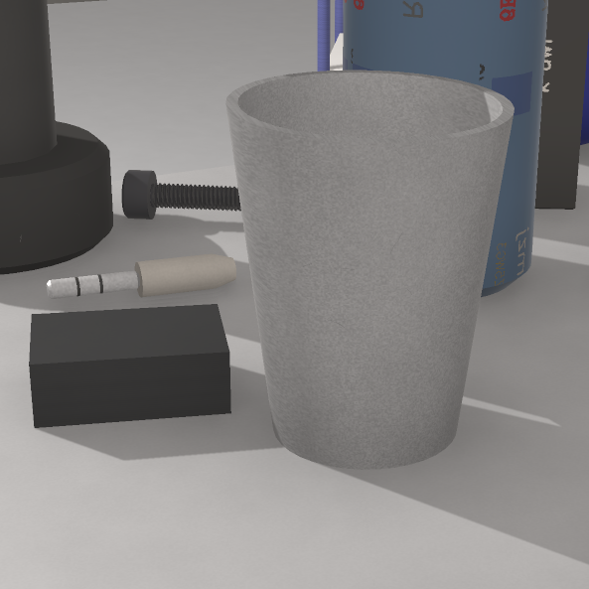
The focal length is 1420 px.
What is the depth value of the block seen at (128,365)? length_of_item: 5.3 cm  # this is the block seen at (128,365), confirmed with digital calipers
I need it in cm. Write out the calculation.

Actual size ≈ 5.3 cm (from the question)
Edge pixels: (30, 371), (229, 357)
Apparent size = √((229 − 30)² + (371 − 357)²) = 199 px
Distance from the camera = focal length × actual size ÷ apparent size = 1420 × 5.3 ÷ 199 = 37.8 cm
